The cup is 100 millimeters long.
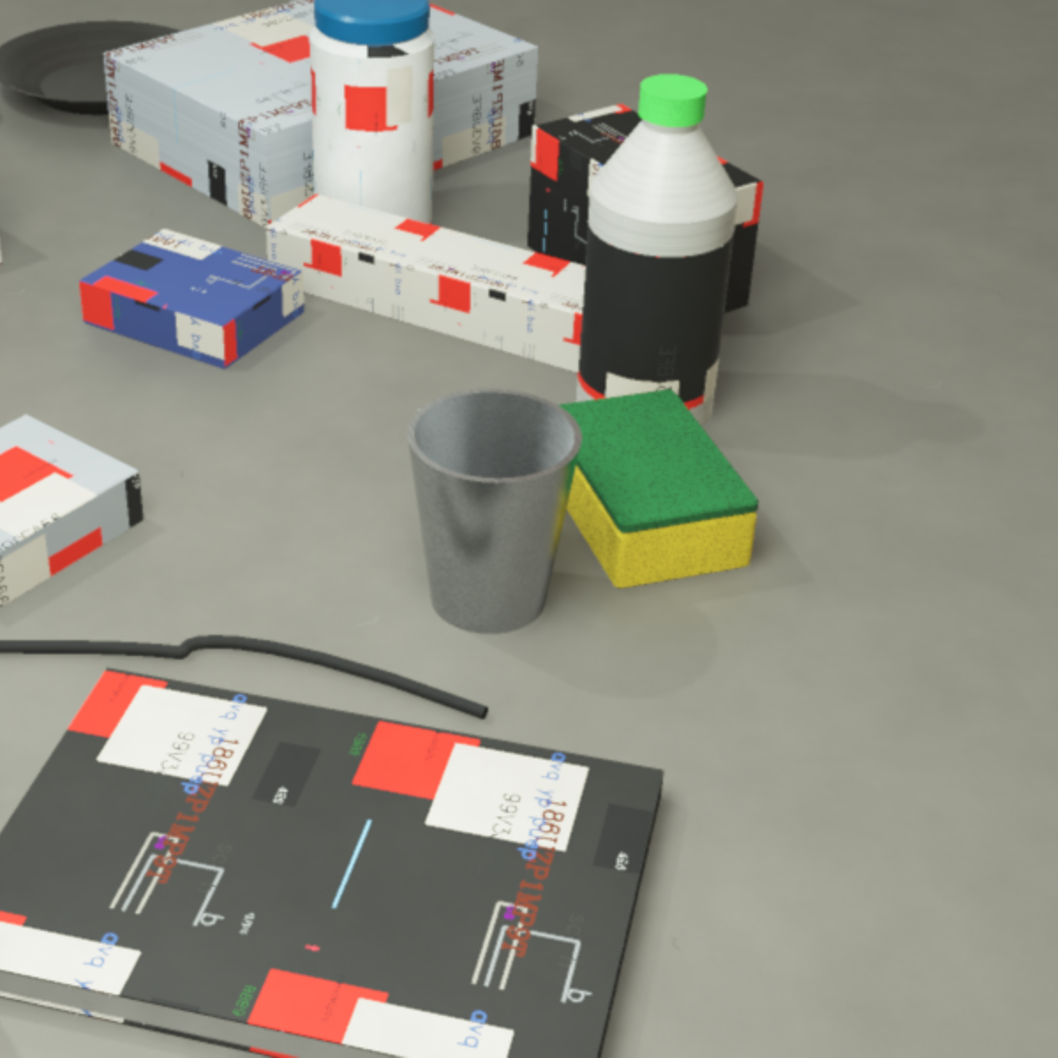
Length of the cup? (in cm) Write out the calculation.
Actual span = 10.0 cm (given)
No estimate is needed, so the answer is 10.0 cm.
